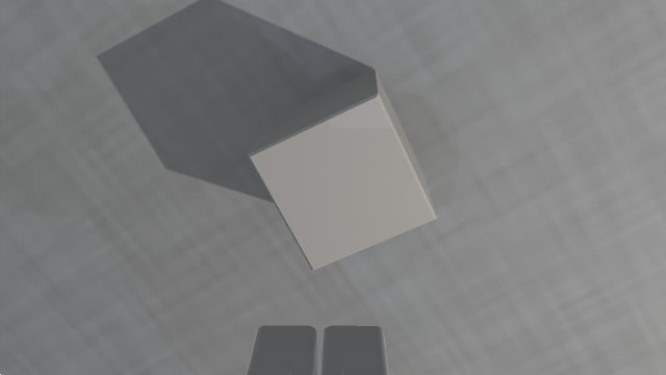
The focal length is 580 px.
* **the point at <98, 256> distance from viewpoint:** 192mm
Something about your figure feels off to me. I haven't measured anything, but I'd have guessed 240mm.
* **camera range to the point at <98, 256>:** 192mm
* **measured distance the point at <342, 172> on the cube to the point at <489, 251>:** 69mm
